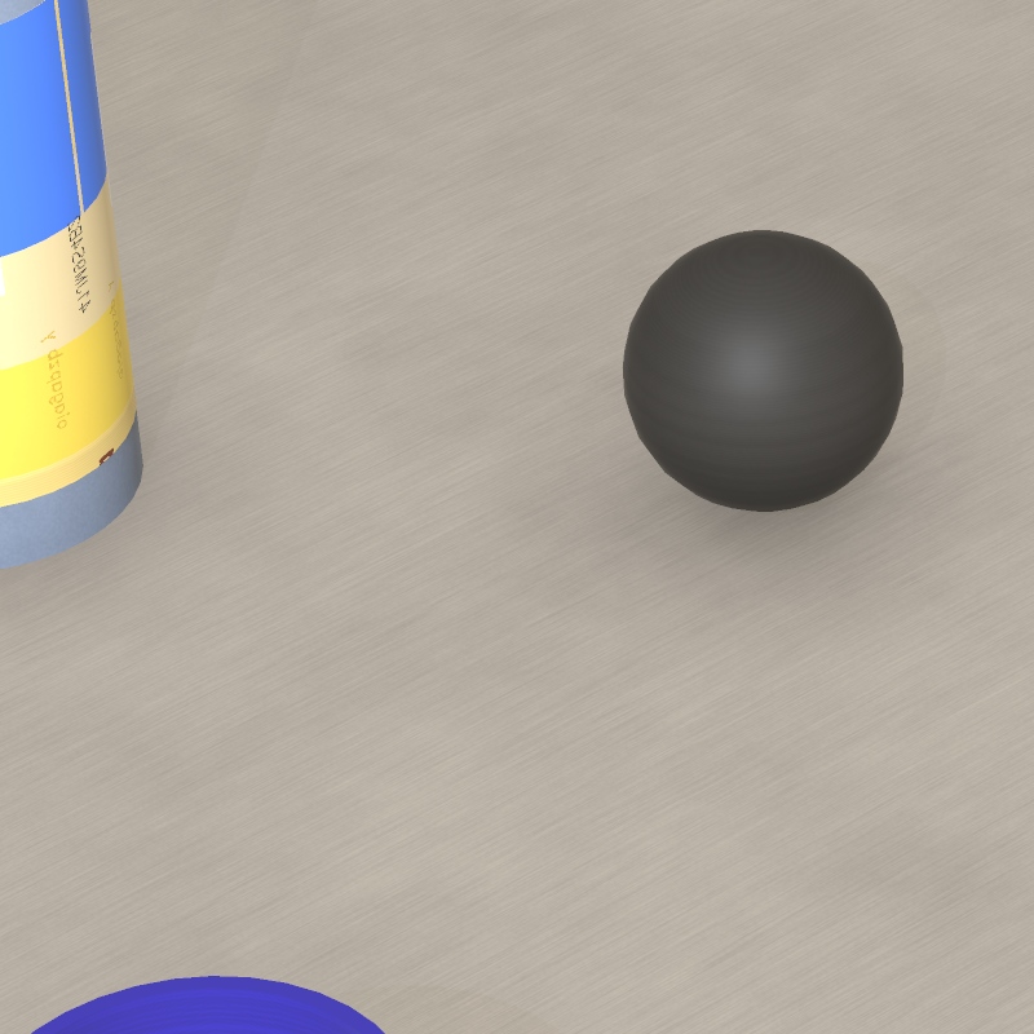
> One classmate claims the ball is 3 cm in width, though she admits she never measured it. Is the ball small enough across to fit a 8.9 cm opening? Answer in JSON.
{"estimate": true}
